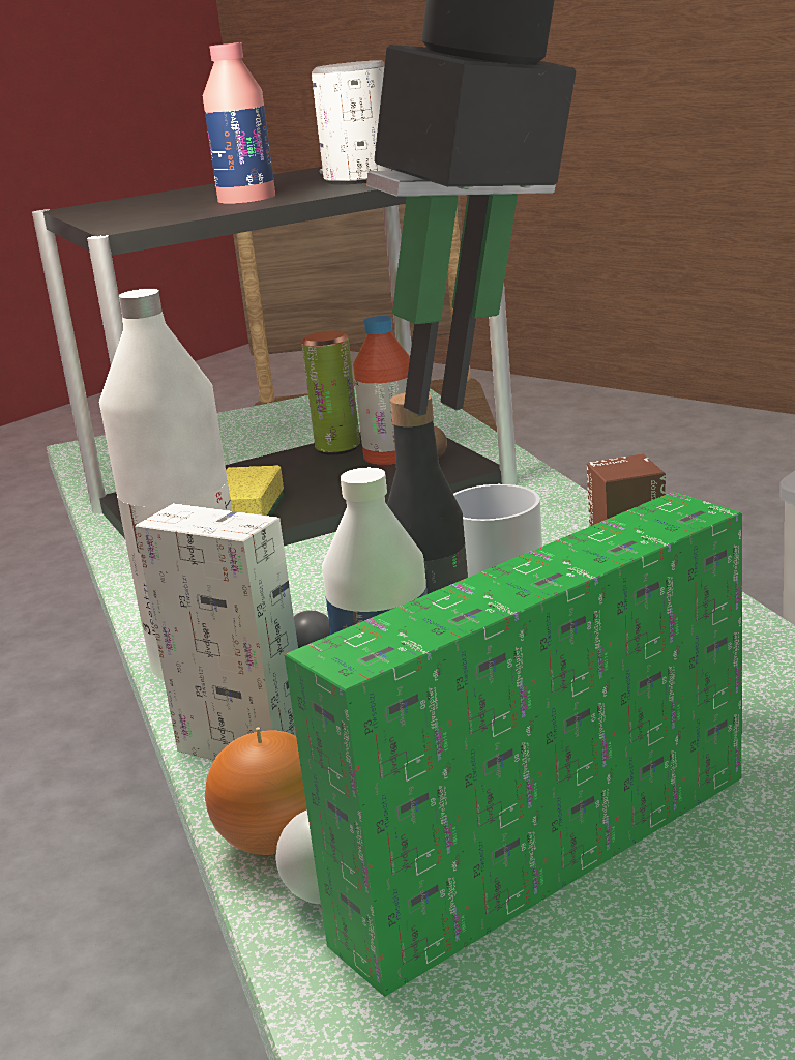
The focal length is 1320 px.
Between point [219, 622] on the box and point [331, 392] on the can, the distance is 62 cm.
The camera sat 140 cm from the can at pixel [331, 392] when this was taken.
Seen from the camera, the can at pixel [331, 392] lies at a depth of 140 cm.
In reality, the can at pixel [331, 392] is 5 cm wide.
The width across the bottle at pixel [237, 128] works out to 5 cm.
